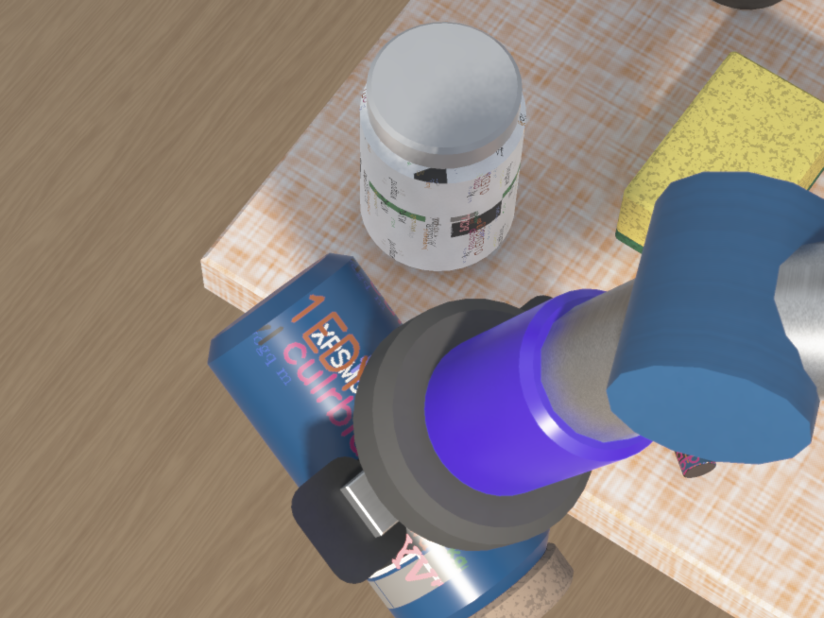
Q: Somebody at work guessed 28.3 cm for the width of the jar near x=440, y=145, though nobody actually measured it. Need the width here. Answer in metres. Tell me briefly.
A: Edge to edge, the jar near x=440, y=145 spans 0.065 m.
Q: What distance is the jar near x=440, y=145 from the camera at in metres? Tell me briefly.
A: In camera coordinates, the jar near x=440, y=145 has a depth of 0.874 m.
